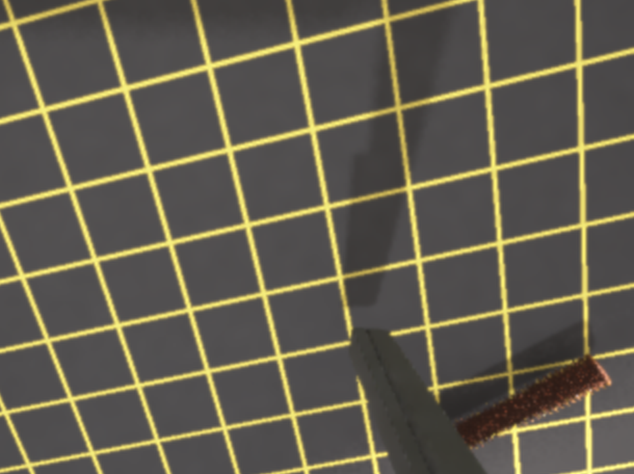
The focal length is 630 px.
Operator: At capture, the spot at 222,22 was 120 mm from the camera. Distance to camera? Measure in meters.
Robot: The answer is 0.12 meters.
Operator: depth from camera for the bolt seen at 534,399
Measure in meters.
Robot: 0.158 meters from the camera.
